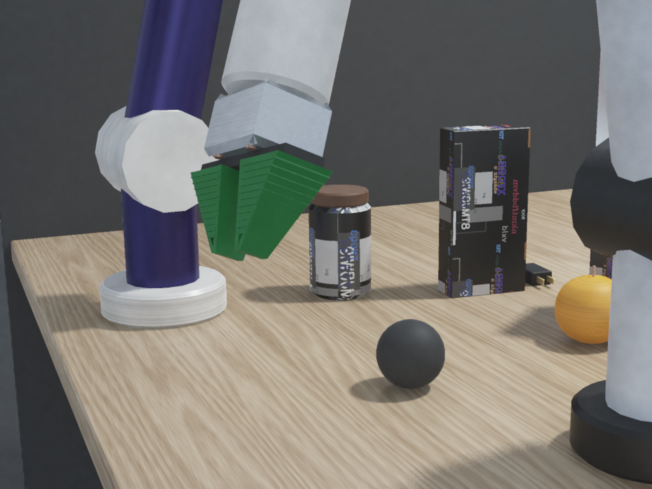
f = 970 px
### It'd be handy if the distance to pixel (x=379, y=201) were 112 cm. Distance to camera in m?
around 1.565 meters

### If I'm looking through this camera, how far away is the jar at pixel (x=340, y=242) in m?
around 1.029 meters

